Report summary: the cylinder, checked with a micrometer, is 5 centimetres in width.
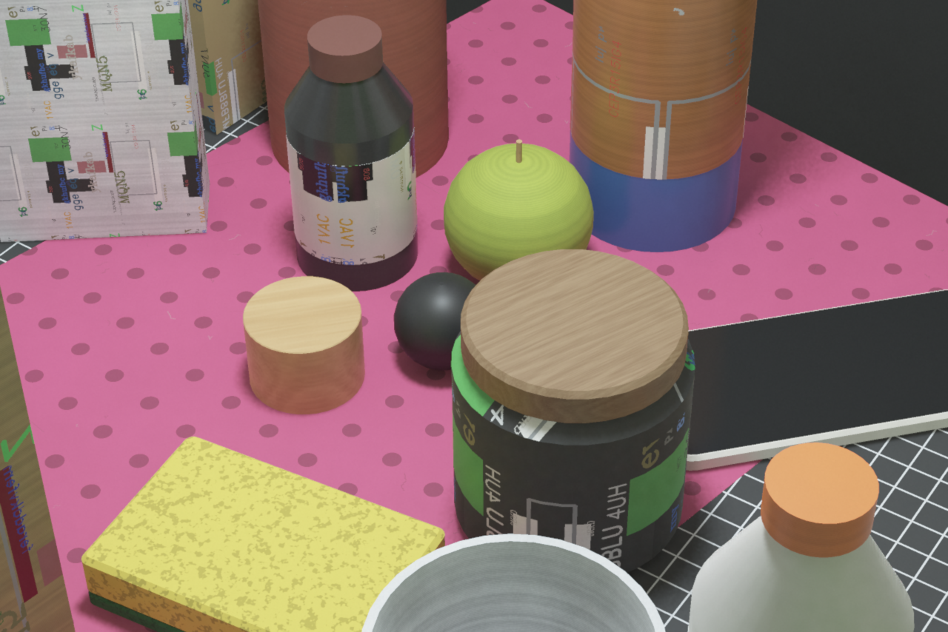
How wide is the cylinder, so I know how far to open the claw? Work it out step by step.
True size = 5.0 cm (as stated)
So the width is 5.0 cm.
